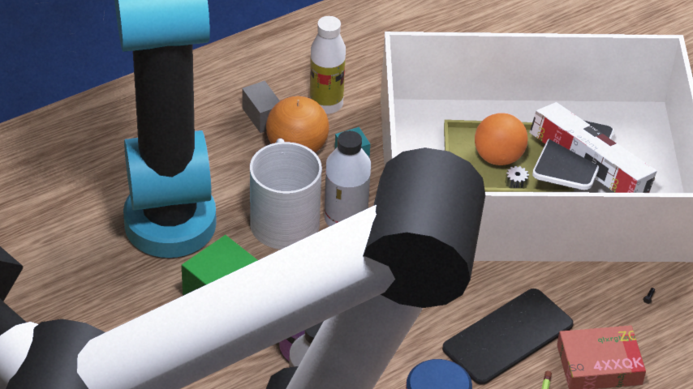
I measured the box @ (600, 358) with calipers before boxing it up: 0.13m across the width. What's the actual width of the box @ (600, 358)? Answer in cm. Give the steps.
Actual size = 13.0 cm, as given
Answer: 13.0 cm
